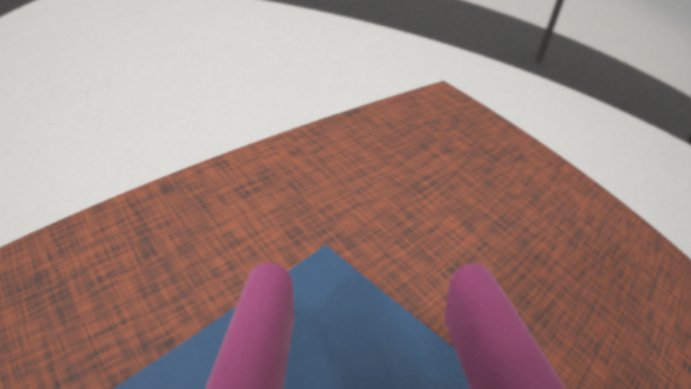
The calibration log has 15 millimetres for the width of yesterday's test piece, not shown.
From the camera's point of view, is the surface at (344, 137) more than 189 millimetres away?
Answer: yes
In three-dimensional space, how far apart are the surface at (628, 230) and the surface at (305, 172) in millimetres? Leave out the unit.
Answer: 186
